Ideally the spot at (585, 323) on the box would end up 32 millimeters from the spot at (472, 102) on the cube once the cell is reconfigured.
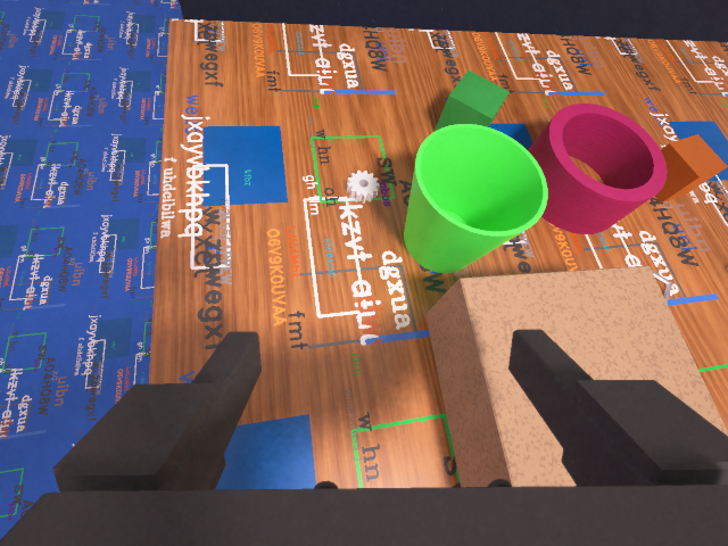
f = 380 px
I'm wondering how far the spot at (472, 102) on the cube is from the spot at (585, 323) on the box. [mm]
196
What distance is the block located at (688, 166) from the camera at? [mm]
319
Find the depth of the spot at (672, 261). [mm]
322
